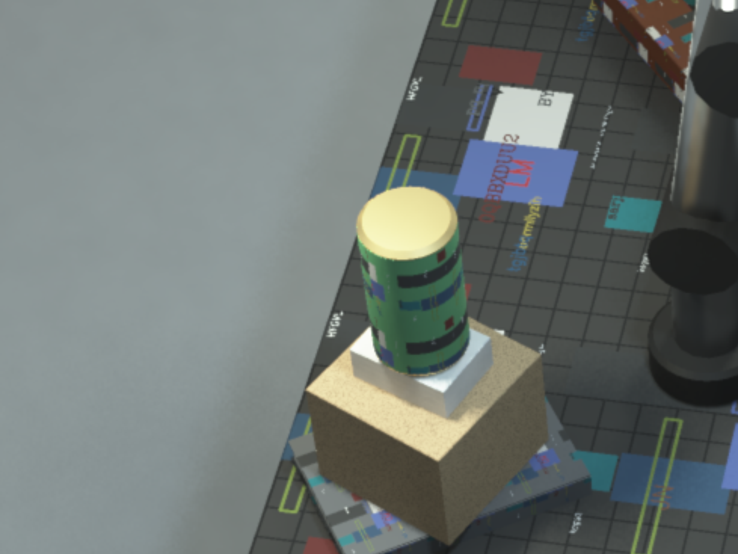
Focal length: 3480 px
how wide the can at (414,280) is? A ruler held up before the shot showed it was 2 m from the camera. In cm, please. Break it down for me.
Distance: about 200.0 cm, as given
Edge pixels: (366, 287), (463, 274)
Span in pixels = sqrt((463 - 366)^2 + (287 - 274)^2) = 98 px
Real span = distance * span in pixels / focal length = 200.0 * 98 / 3480 = 5.6 cm
